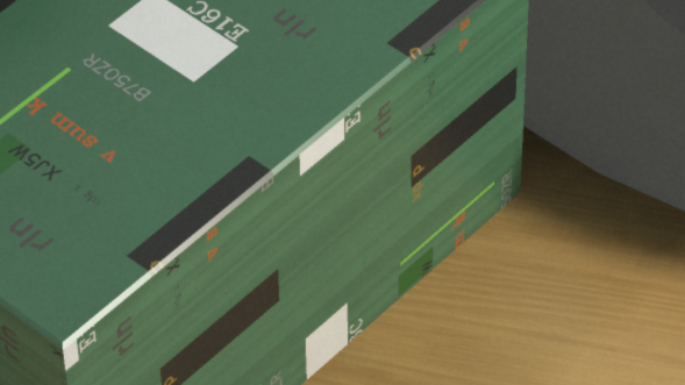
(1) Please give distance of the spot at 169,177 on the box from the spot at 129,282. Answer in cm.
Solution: roughly 2.6cm
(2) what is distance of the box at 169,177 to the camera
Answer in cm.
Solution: roughly 61.2cm
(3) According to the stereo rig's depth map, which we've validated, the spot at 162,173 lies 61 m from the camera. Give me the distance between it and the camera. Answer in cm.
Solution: About 61.2cm, going by the photo. Is 61 m a typo?
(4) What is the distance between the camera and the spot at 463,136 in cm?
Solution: roughly 66.6cm
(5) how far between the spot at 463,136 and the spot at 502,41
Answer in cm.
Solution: roughly 2.2cm
